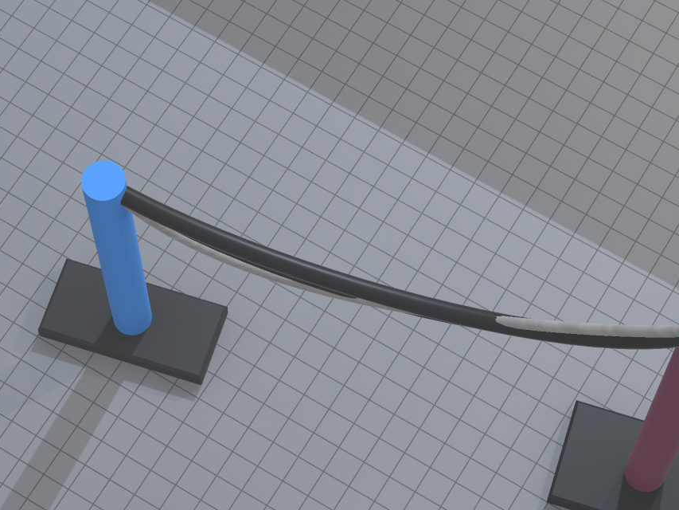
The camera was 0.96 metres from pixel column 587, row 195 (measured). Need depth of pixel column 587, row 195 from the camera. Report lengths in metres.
0.96
